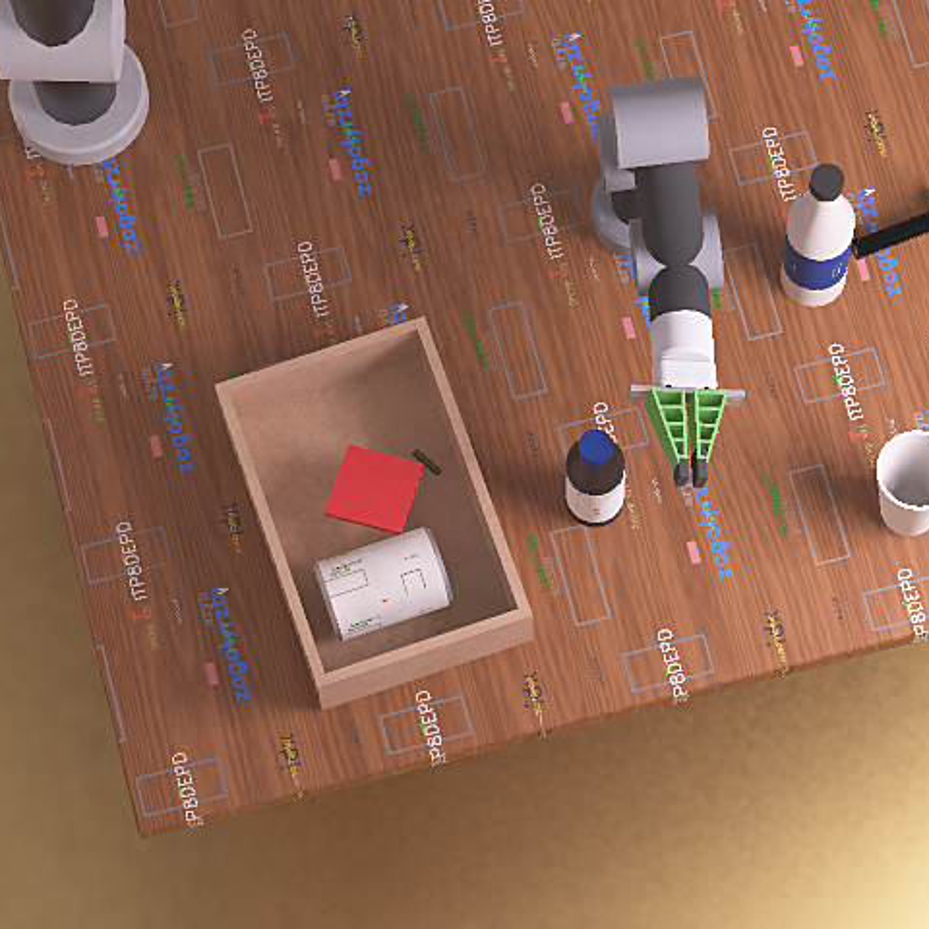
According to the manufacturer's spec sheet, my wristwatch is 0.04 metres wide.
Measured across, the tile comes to 0.07 metres.
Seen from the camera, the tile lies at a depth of 3.69 metres.
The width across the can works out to 0.07 metres.
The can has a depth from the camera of 3.64 metres.
